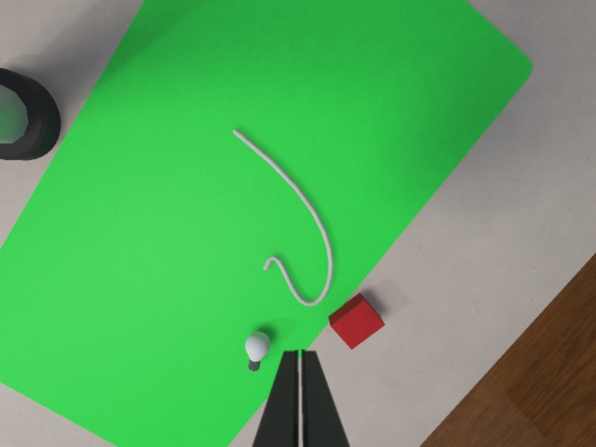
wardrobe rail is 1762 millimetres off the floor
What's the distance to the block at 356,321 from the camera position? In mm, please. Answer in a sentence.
It's roughly 343 millimetres from the lens.
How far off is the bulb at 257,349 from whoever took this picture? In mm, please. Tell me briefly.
About 340 millimetres.
